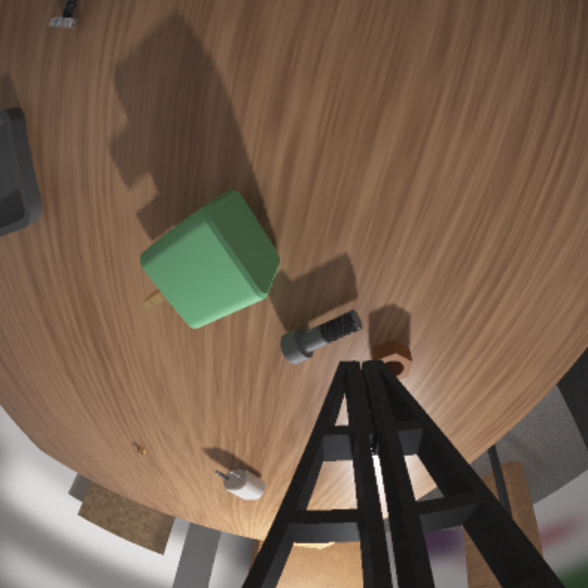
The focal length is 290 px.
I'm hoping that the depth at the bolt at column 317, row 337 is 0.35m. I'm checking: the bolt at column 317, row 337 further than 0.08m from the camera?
yes
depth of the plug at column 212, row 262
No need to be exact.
0.09m
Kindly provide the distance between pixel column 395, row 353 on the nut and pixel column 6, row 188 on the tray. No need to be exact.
0.25m
